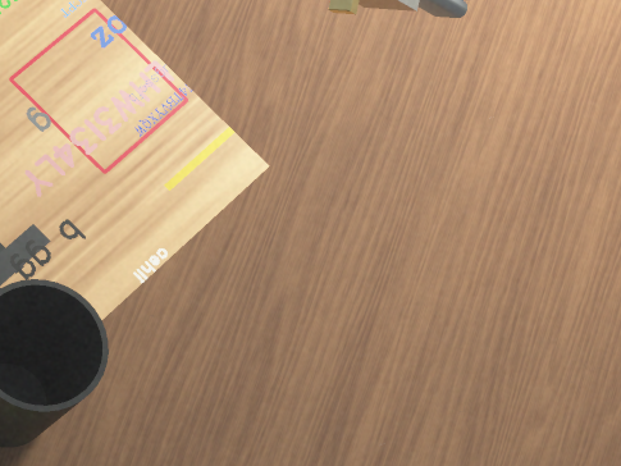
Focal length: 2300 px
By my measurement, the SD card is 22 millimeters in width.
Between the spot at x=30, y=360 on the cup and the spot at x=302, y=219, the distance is 186 millimeters.
